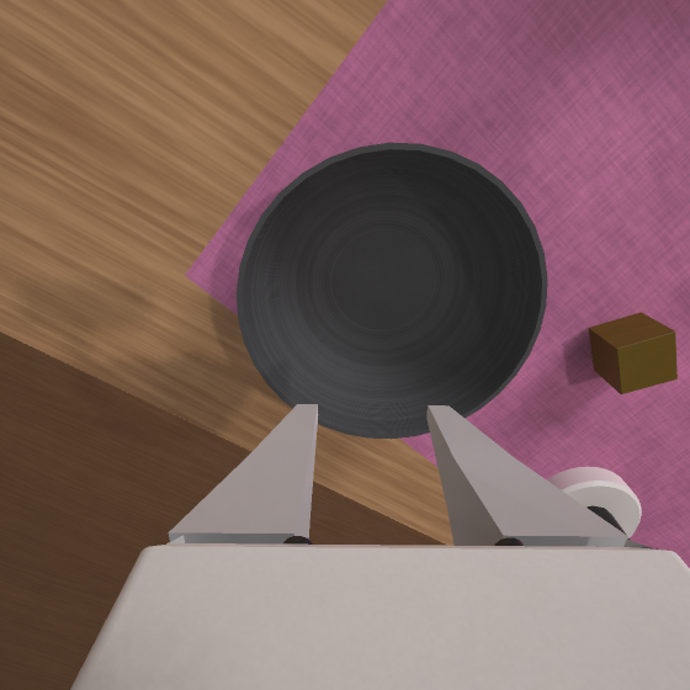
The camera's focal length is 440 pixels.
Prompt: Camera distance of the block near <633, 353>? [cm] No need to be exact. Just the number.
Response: 28

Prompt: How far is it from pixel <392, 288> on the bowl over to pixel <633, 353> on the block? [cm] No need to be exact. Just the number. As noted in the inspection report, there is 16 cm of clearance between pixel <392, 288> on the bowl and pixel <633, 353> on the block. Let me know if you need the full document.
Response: 16

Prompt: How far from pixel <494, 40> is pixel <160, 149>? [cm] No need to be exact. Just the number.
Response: 20

